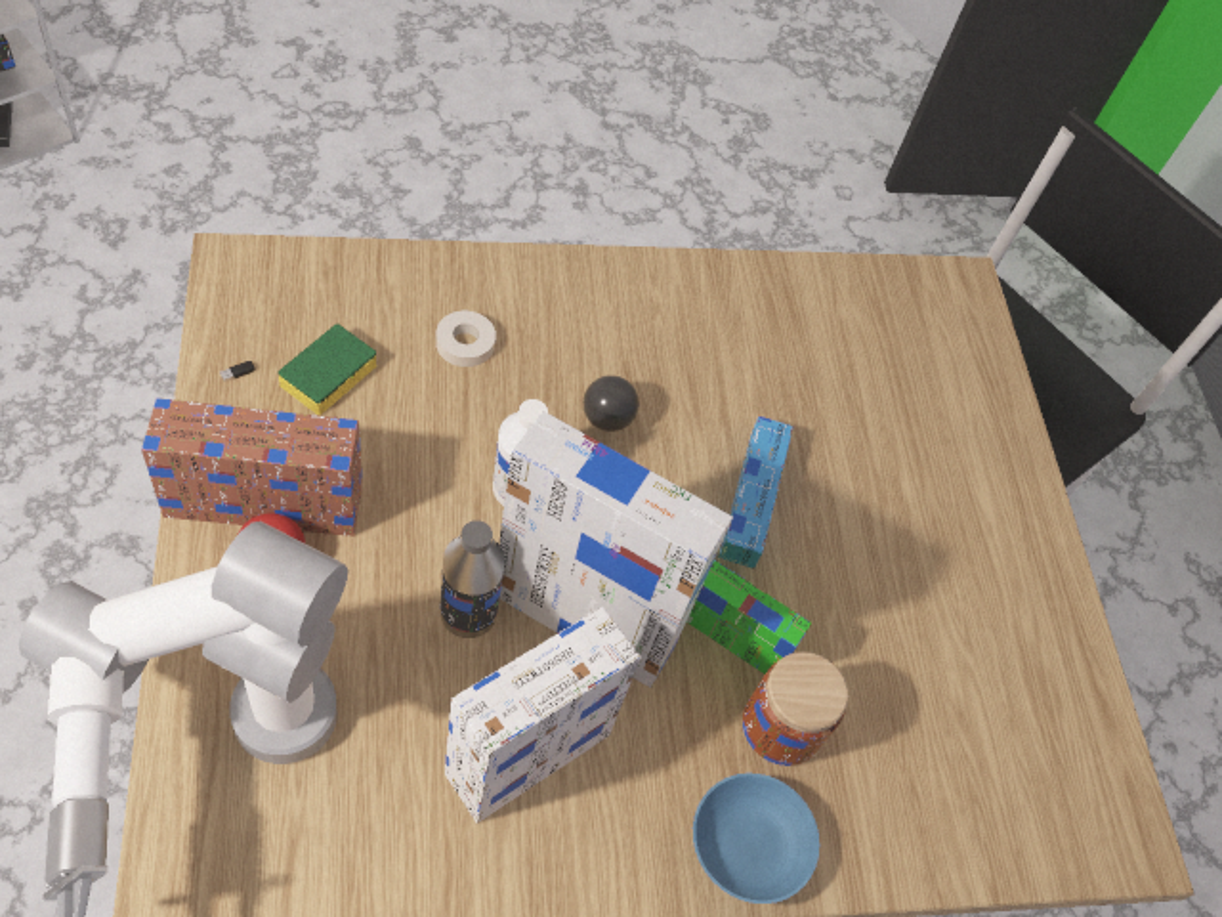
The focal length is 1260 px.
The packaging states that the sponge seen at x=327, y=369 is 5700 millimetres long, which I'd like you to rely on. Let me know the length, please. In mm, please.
That 5700 millimetres doesn't fit this picture. I'd estimate 102 millimetres.
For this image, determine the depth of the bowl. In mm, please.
1258 millimetres
